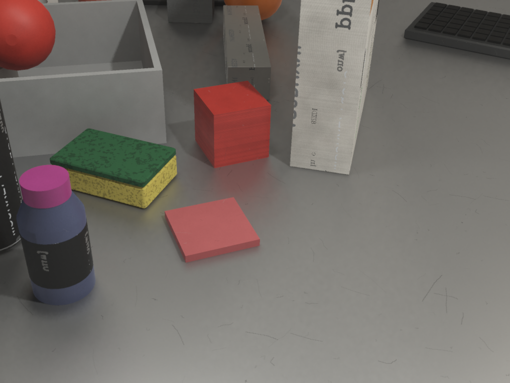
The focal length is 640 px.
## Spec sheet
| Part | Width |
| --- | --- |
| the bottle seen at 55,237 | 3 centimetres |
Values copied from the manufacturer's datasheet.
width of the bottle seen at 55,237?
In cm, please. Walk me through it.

Actual size ≈ 3.0 cm (your figure)
No estimate is needed, so the answer is 3.0 cm.
